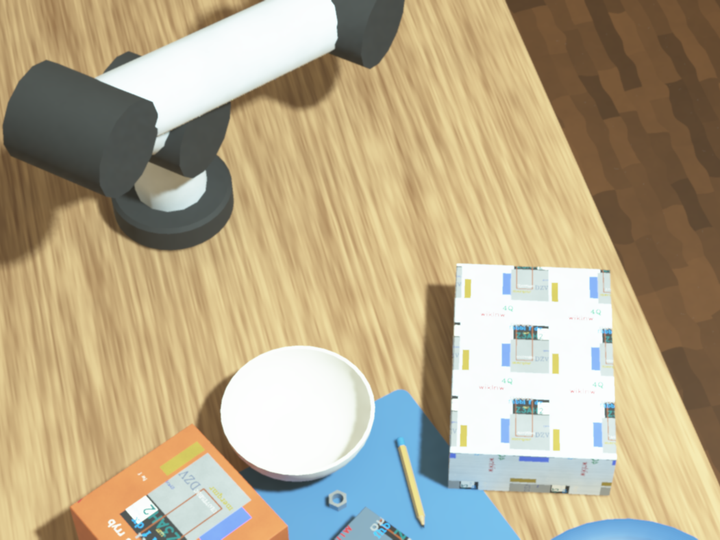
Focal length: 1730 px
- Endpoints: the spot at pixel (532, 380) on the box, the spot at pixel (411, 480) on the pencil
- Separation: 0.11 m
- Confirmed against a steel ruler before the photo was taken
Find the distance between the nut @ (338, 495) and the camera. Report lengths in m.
1.21 m
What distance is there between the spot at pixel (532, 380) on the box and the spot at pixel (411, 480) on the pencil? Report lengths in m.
0.11 m
